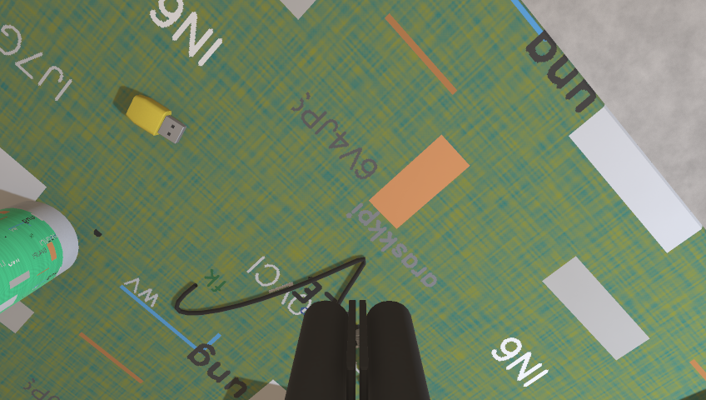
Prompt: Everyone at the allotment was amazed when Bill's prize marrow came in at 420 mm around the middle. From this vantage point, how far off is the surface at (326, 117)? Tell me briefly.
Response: The z-distance from the camera to the surface at (326, 117) is 252 mm.

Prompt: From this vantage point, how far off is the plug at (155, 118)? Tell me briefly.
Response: In camera coordinates, the plug at (155, 118) has a depth of 248 mm.

